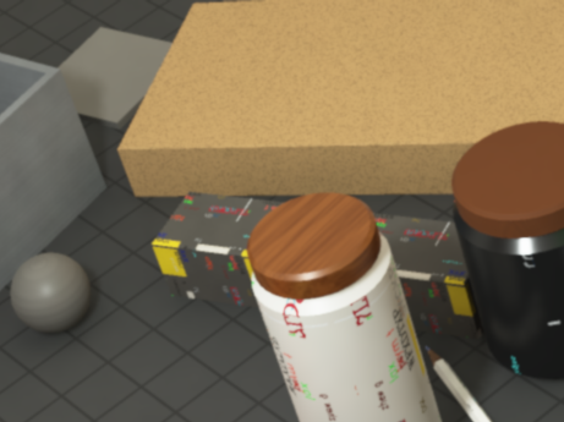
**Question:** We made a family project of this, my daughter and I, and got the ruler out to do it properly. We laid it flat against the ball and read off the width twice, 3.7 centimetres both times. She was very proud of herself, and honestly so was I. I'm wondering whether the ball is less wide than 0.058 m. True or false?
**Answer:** True.

